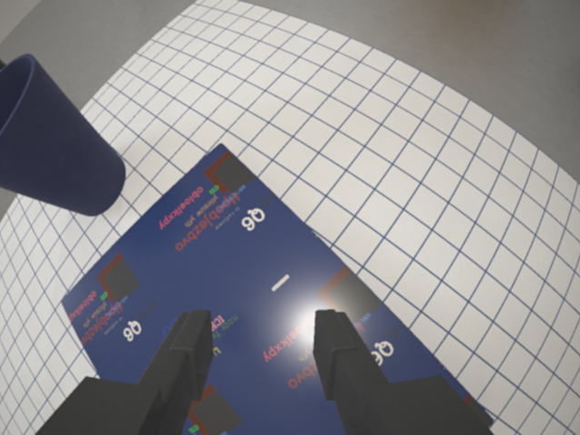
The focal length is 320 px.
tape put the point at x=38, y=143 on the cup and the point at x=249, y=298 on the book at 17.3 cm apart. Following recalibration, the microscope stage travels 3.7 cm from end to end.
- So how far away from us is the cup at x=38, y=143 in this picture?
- 15.3 cm.
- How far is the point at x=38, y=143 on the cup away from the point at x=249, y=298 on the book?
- I get 17.3 cm.
